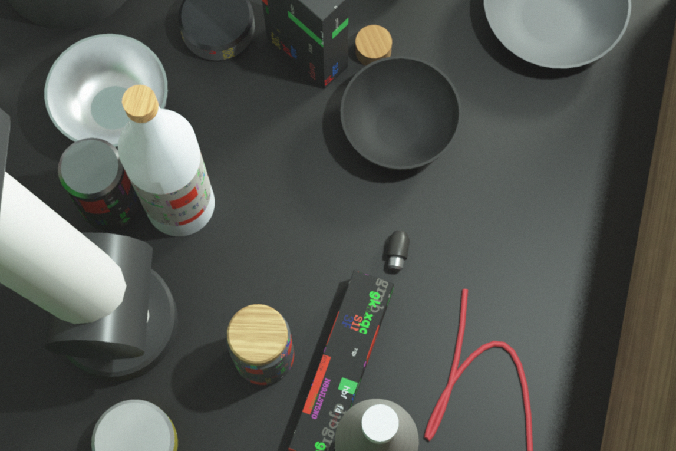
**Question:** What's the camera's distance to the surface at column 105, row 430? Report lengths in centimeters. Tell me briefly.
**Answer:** It's roughly 132.6 centimetres from the lens.

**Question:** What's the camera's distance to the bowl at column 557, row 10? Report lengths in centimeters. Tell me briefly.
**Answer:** The camera is 149.3 centimetres from the bowl at column 557, row 10.

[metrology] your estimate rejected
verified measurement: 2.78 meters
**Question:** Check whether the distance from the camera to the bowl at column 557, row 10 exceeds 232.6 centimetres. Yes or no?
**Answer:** Yes.

